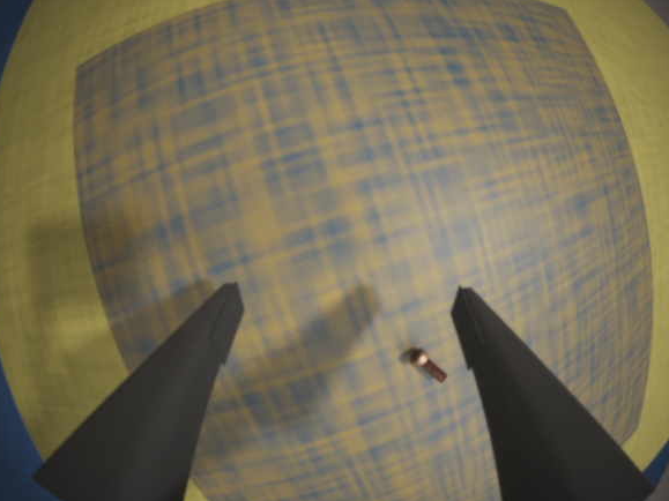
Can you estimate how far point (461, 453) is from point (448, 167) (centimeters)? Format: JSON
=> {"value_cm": 14.6}
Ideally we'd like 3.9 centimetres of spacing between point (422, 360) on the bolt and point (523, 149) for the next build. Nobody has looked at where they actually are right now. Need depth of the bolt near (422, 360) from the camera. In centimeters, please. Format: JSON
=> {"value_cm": 11}
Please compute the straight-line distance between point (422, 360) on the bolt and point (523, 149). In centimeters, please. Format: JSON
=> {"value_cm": 11.7}
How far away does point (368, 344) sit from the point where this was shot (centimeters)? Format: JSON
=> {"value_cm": 11.6}
